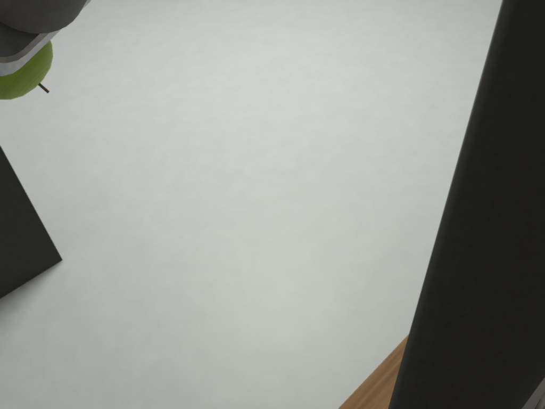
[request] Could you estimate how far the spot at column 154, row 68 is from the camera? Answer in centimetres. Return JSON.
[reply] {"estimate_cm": 223.5}
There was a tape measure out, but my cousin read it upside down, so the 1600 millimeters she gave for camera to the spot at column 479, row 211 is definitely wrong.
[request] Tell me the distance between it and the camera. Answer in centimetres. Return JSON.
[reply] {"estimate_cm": 15.7}
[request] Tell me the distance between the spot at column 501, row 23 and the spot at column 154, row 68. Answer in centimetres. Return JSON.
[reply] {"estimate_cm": 224.8}
